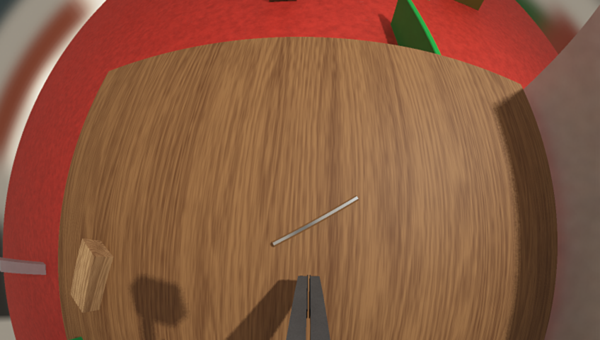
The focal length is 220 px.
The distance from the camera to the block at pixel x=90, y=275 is 0.132 m.
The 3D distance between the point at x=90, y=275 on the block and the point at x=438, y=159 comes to 0.384 m.
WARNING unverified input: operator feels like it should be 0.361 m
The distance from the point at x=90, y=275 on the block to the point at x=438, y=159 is 0.384 m.
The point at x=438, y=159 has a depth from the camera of 0.183 m.
